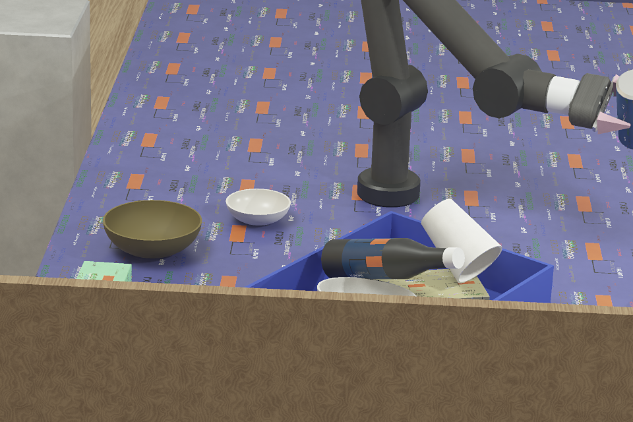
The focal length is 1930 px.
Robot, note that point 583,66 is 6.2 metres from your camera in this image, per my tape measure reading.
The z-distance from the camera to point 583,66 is 6.2 metres.
